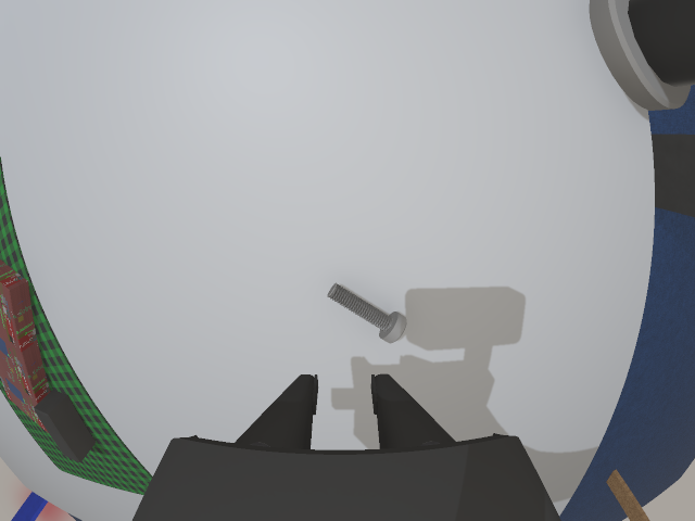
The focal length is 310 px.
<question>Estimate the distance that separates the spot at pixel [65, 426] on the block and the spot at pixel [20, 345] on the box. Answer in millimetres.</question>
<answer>Around 85 mm</answer>
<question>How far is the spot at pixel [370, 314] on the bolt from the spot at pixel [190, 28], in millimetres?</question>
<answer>Around 171 mm</answer>
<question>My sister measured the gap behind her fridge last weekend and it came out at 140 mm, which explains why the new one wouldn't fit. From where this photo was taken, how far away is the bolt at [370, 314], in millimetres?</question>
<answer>Around 143 mm</answer>
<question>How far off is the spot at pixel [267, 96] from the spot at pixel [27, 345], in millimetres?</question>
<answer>Around 281 mm</answer>
